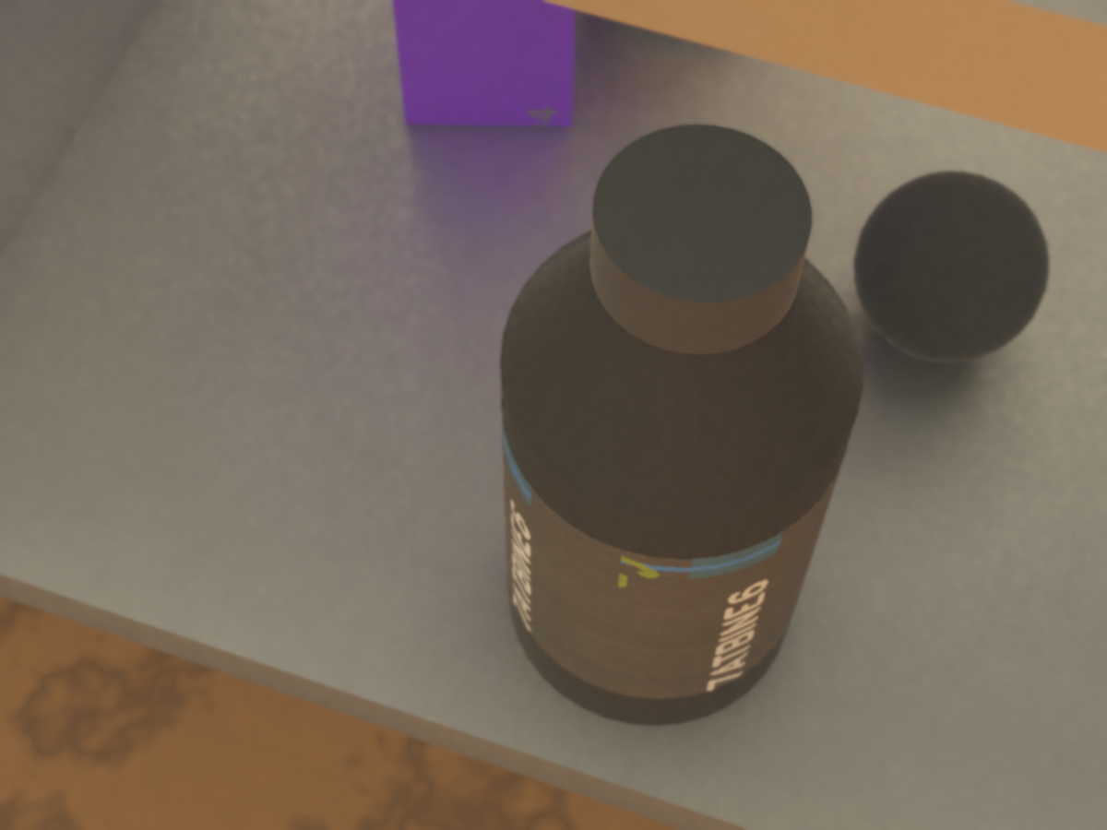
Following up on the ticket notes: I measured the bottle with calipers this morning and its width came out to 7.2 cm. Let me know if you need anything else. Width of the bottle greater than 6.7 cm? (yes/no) Yes.
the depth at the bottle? Approximately 33 cm.
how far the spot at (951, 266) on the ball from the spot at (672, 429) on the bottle Approximately 15.3 cm.
